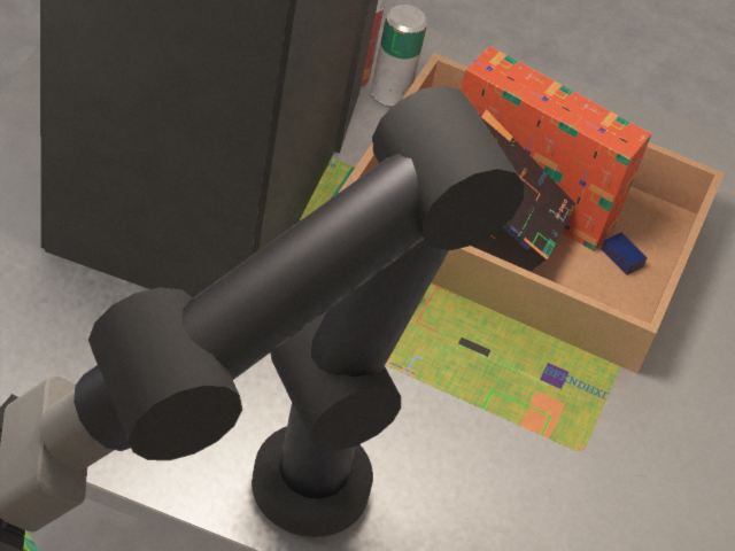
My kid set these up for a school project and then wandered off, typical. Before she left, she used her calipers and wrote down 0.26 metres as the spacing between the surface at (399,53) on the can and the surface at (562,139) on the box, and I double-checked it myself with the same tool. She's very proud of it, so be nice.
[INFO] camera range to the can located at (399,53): 1.99 metres.
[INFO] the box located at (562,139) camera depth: 1.86 metres.
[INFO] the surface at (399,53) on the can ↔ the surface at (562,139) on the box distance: 0.26 metres.
